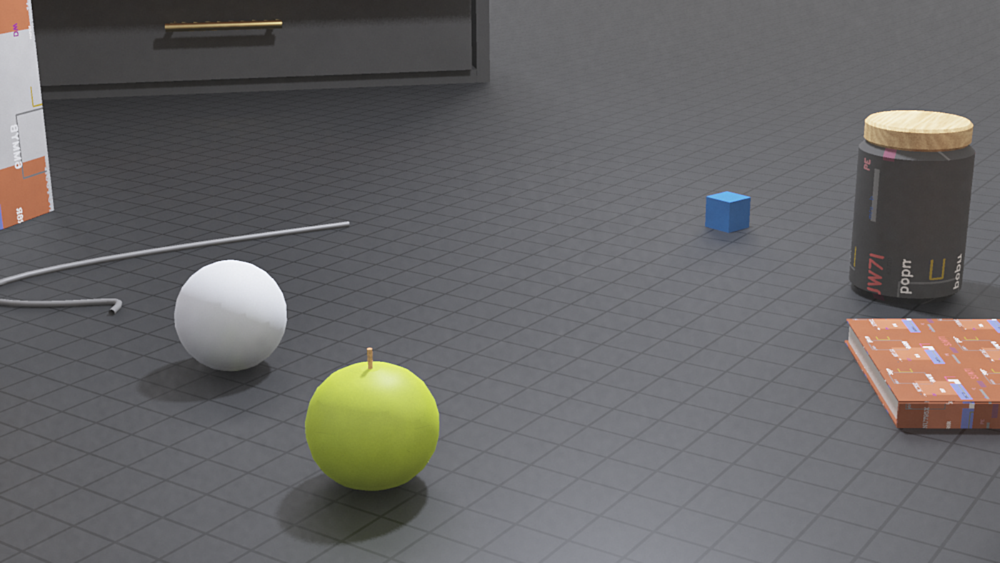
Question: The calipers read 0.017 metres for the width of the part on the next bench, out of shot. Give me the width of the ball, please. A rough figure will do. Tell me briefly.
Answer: The ball: about 0.06 metres.

